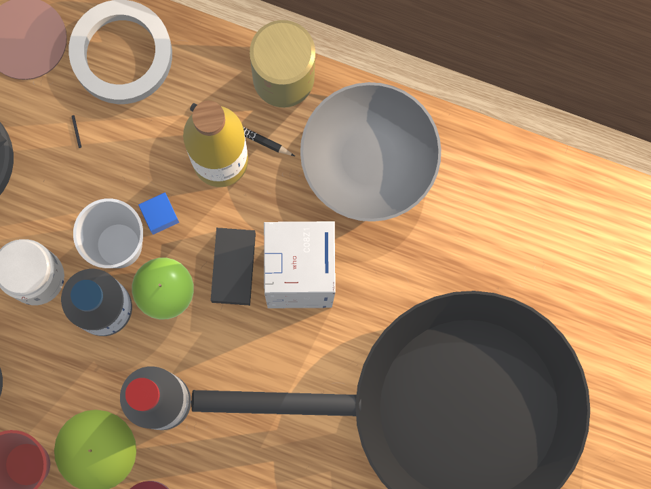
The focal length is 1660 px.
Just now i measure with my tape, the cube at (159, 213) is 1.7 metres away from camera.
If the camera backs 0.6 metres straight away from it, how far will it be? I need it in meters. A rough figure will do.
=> 2.3 metres
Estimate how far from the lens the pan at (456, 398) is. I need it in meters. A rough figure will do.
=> About 1.7 metres
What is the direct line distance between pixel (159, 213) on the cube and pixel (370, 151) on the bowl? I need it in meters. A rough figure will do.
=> About 0.2 metres
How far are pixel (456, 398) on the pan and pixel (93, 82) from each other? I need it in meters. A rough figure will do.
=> About 0.5 metres
